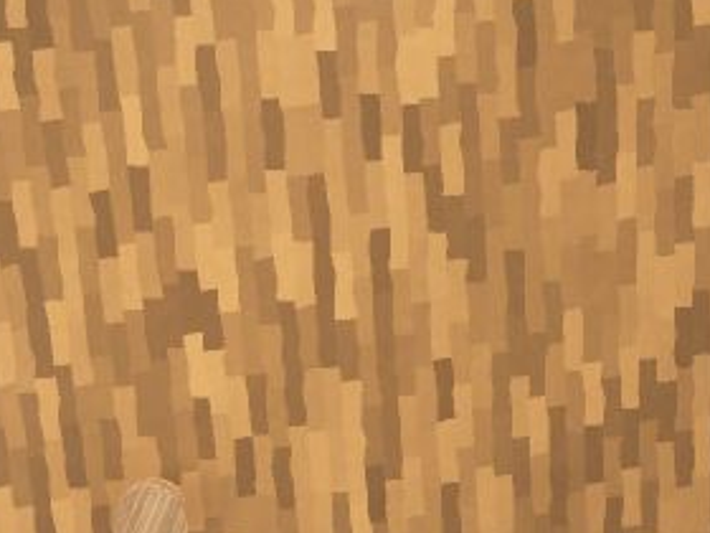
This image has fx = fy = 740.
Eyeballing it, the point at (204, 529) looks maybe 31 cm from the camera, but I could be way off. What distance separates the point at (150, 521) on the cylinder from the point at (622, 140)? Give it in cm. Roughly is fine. approximately 34 cm
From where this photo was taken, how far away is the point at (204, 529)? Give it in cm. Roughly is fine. approximately 41 cm
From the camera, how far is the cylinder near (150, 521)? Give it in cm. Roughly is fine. approximately 38 cm
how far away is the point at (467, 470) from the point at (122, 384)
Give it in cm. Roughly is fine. approximately 21 cm
